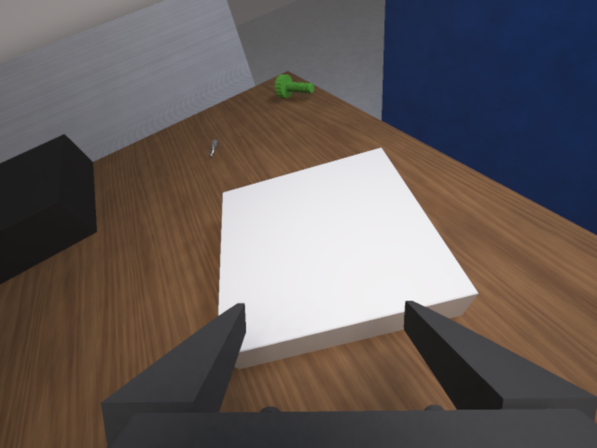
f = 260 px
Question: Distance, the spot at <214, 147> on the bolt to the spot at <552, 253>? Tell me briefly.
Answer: Somewhere around 43.3 cm.

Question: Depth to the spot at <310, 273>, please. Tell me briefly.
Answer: The spot at <310, 273> sits about 20.5 cm away.

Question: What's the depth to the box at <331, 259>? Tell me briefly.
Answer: It's roughly 20.9 cm from the lens.

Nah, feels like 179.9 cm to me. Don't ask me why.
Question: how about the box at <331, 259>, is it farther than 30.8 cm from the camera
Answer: No

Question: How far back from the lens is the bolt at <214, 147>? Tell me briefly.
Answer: The depth is 42.5 cm.

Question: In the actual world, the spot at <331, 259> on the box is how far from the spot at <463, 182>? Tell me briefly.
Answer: That's roughly 18.3 cm.

